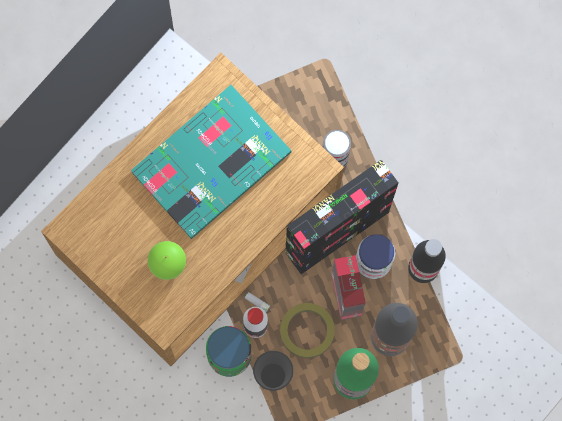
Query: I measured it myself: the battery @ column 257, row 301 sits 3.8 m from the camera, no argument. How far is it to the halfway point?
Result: That would be 1.9 m.
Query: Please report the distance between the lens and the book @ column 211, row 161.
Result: 3.59 m.
